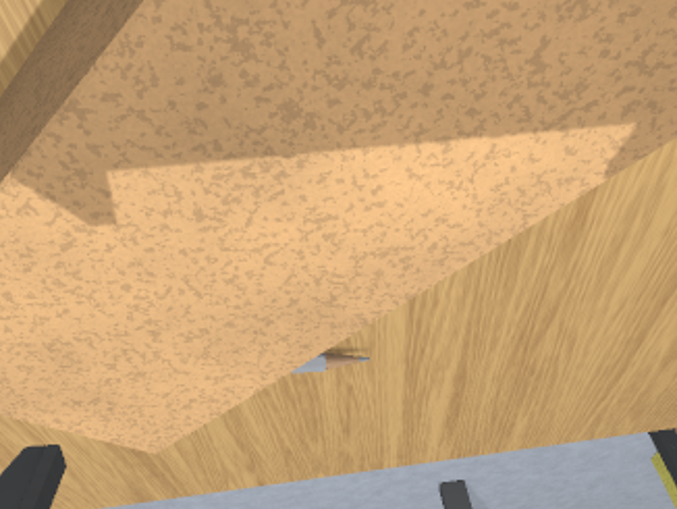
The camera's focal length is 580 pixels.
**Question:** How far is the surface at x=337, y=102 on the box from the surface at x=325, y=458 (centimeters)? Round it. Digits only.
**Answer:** 33

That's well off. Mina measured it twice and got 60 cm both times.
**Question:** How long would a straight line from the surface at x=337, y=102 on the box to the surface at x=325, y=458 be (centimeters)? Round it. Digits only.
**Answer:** 60

